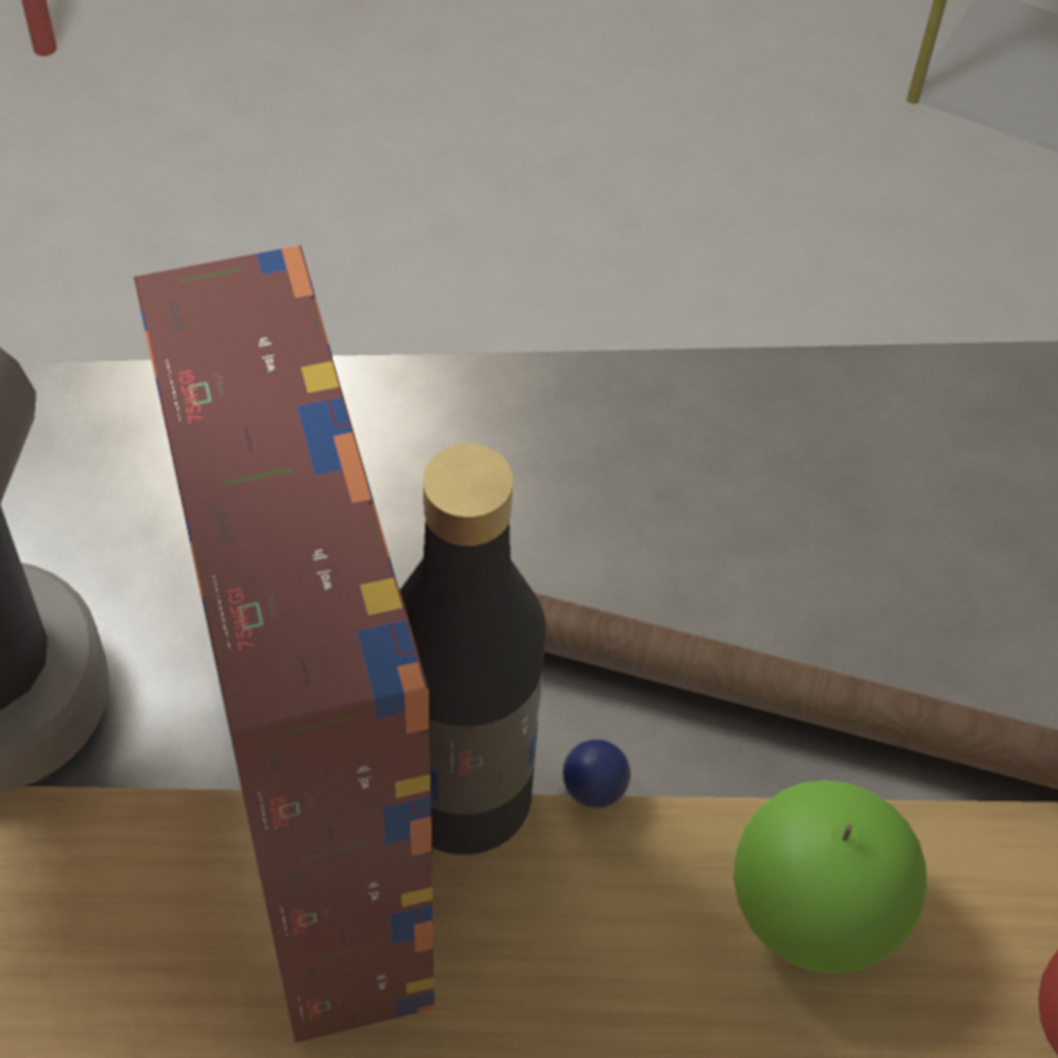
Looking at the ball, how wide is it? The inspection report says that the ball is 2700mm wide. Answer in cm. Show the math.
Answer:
2700mm can't be right, so I'll go by the picture.
Distance ≈ 77.1 cm
Endpoints: (572, 797), (620, 749)
Size in the image = √((620 − 572)² + (797 − 749)²) = 68 px
Focal length ≈ 1820 px
Actual size = distance × size in the image ÷ focal length = 77.1 × 68 ÷ 1820 = 2.9 cm
